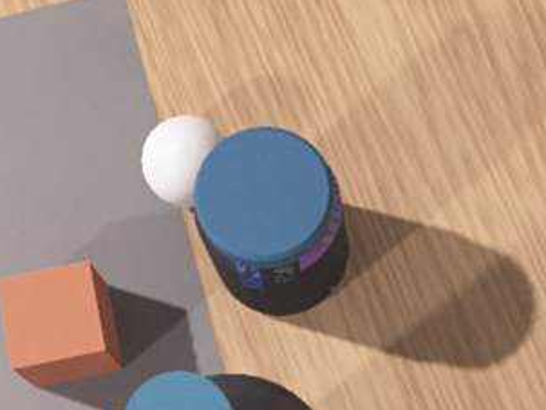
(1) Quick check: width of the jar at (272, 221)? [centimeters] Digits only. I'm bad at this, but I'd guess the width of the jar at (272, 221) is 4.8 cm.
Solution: 6.4
